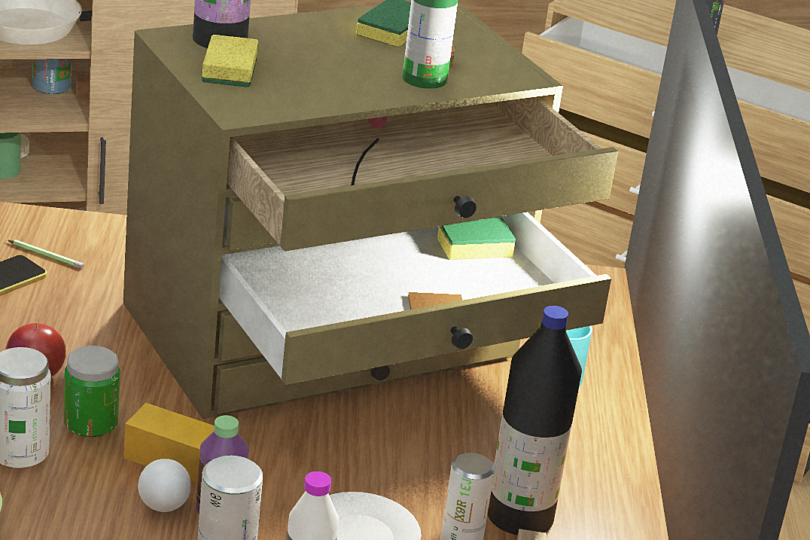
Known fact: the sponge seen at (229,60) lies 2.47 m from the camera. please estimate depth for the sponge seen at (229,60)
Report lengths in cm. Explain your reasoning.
Depth = 247.0 cm (given)
There's nothing to calculate: the depth is 247.0 cm.
